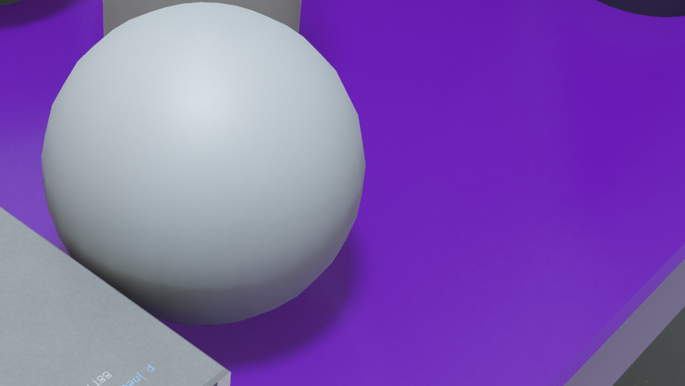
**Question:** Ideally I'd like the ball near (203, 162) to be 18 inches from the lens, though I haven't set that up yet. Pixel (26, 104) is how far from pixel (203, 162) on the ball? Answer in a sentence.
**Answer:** That's roughly 4.5 inches.

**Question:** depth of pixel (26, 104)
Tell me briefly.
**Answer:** Roughly 13.7 inches.

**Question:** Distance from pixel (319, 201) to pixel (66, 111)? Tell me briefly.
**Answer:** Around 2.1 inches.

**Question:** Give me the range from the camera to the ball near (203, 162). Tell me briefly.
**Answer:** Around 9.8 inches.

